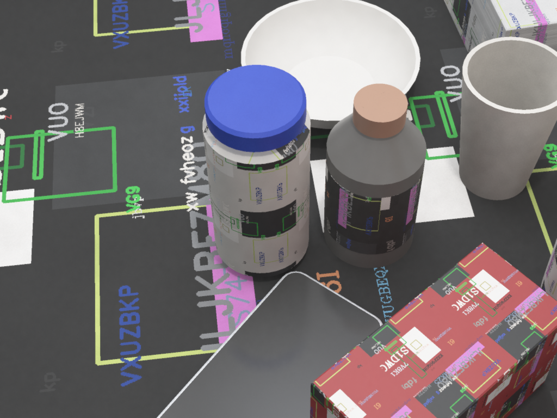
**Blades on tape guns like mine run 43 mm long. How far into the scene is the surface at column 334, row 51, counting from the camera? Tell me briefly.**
Maybe 737 mm.

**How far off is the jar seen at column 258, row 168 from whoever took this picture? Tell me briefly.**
530 mm, roughly.

